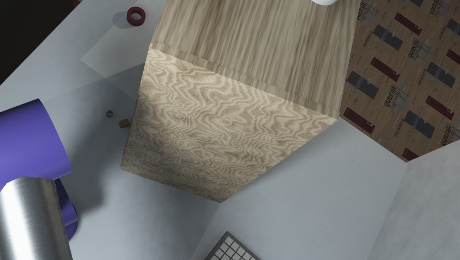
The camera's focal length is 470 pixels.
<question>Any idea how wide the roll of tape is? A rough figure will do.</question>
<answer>The roll of tape measures 5 centimetres across.</answer>
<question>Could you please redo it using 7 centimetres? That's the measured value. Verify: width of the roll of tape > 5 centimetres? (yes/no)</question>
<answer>Yes.</answer>
